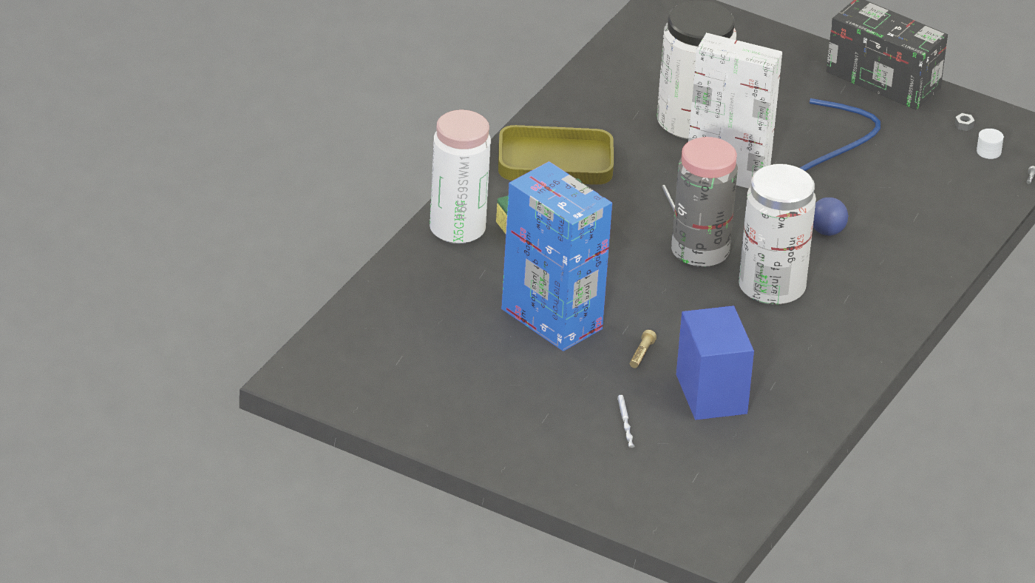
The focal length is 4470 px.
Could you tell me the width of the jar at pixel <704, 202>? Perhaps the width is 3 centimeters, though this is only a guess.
6 centimeters

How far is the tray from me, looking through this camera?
512 centimeters

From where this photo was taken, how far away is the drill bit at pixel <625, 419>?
473 centimeters

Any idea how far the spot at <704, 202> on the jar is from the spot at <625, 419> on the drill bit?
30 centimeters

